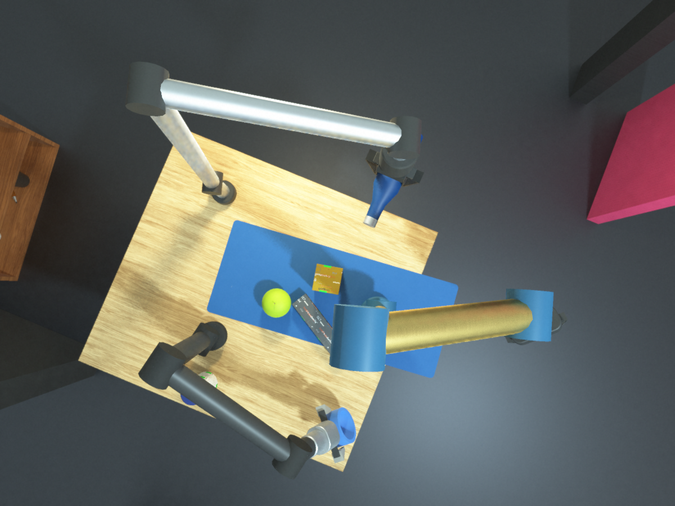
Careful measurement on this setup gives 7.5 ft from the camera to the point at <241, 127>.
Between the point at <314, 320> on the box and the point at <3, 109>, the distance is 6.2 ft.
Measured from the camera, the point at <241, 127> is 7.5 ft away.
